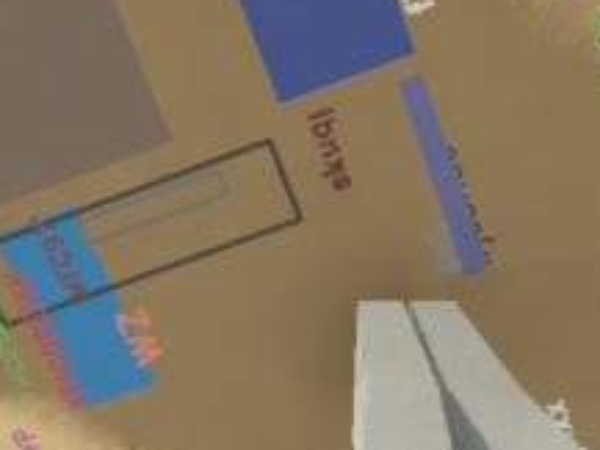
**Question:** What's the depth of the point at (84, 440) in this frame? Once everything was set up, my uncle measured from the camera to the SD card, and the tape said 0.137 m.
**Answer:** 0.13 m

